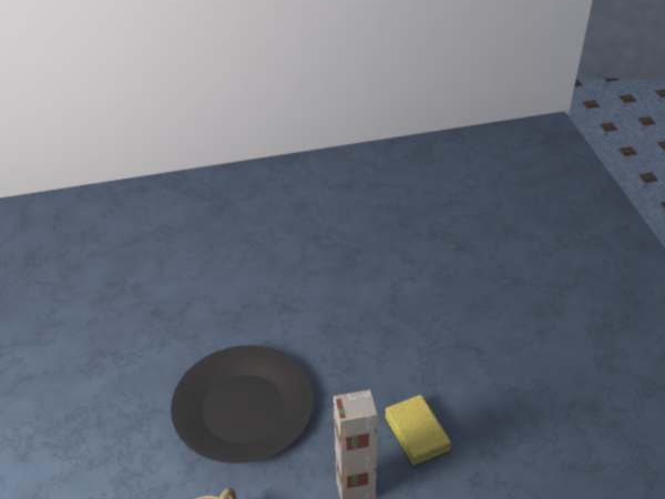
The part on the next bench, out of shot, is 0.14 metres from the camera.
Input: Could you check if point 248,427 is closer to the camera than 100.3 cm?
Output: No
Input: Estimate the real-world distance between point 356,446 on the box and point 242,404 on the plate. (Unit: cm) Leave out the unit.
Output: 28.5
